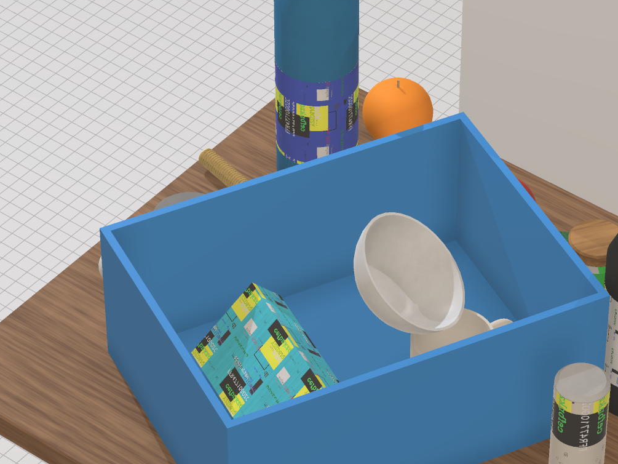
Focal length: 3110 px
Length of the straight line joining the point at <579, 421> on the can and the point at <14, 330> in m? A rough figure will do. 0.6
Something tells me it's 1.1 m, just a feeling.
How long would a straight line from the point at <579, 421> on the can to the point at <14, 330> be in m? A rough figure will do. 0.6
